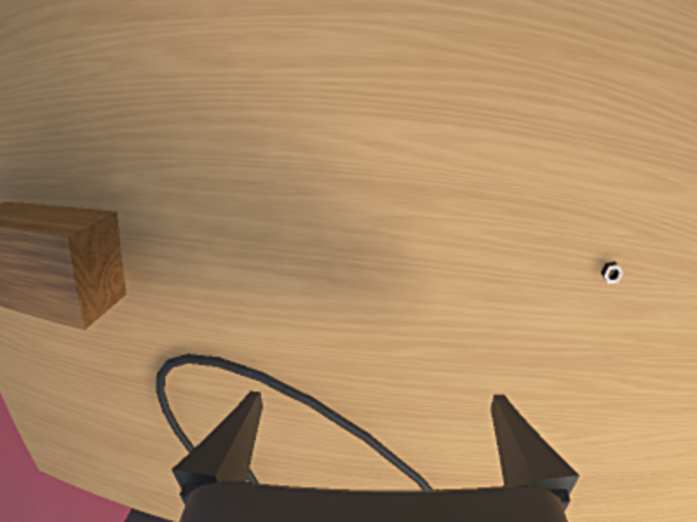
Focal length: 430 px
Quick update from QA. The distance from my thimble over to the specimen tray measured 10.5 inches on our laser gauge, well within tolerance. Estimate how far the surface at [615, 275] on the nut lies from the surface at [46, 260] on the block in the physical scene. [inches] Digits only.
11.2
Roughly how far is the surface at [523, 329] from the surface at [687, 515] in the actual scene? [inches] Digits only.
12.1
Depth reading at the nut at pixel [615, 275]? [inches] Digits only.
7.2
